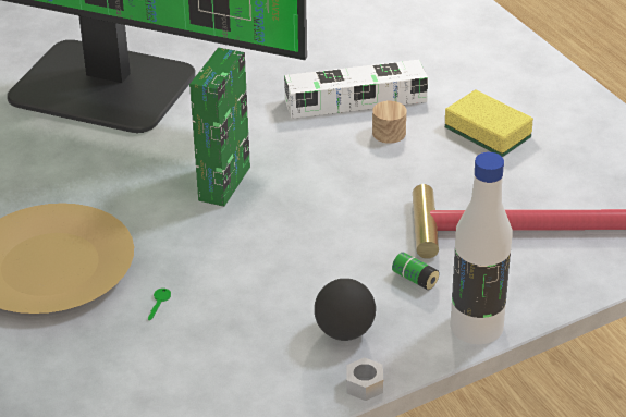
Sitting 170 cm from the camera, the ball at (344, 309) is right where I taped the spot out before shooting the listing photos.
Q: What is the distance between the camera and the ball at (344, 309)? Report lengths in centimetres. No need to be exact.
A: 170 cm.
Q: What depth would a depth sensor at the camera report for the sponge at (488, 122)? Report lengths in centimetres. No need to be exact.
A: It's 204 cm away.
